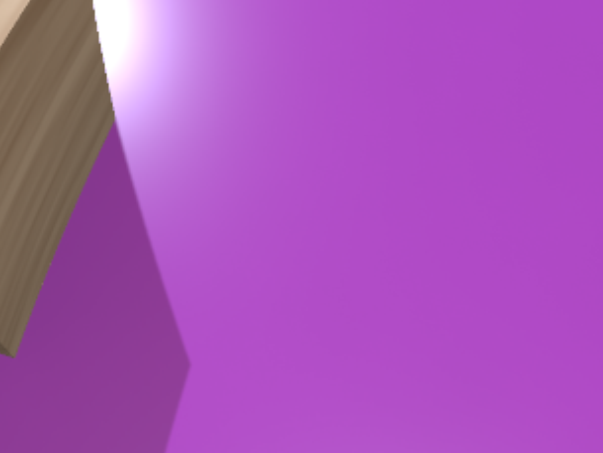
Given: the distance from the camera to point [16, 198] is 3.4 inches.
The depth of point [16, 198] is 3.4 inches.
